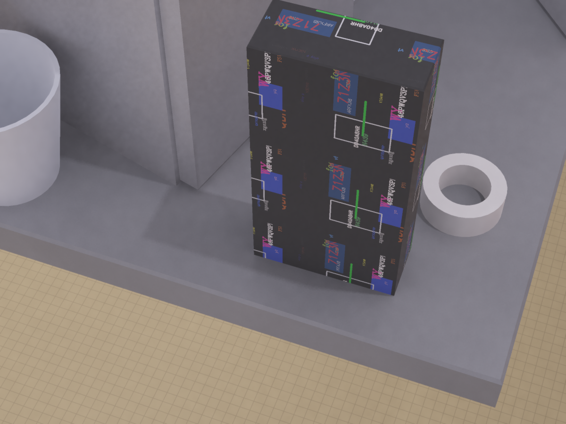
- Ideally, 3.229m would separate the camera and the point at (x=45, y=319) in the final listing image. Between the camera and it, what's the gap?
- around 1.65m
